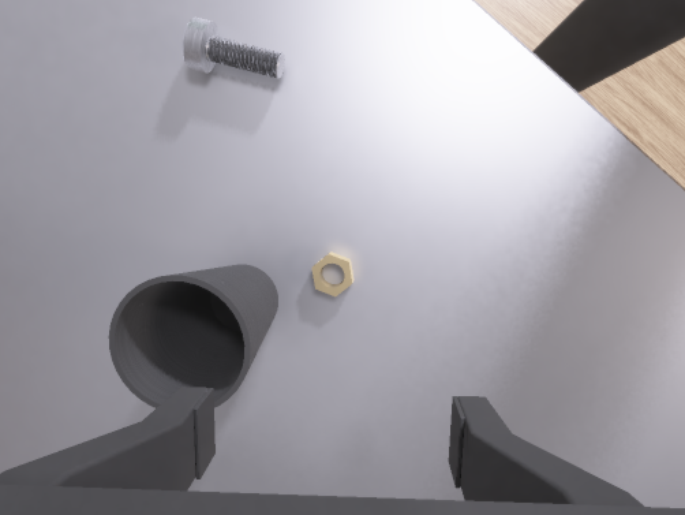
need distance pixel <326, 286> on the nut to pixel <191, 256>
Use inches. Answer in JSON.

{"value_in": 4}

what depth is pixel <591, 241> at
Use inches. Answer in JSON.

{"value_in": 14}

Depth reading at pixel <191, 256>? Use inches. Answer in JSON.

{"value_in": 15}

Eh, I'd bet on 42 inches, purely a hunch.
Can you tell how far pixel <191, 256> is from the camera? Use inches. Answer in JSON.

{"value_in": 15}

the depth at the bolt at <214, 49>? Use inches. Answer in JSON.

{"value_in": 13}

